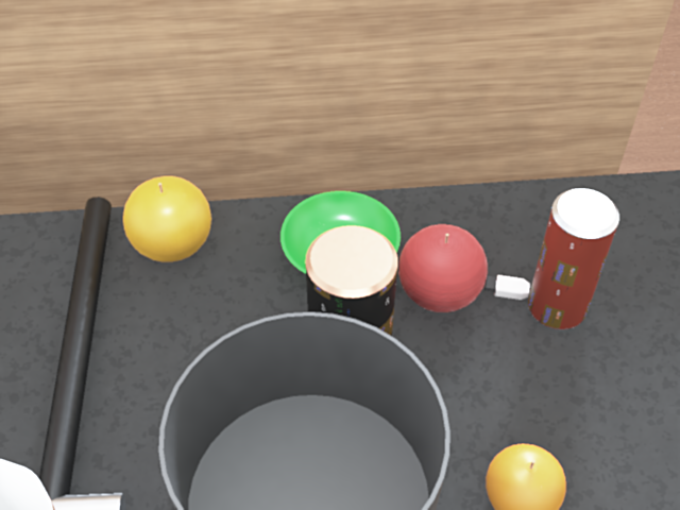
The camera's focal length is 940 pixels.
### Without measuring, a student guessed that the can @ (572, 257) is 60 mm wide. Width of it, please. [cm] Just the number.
5.2

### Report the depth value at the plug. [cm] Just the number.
85.3

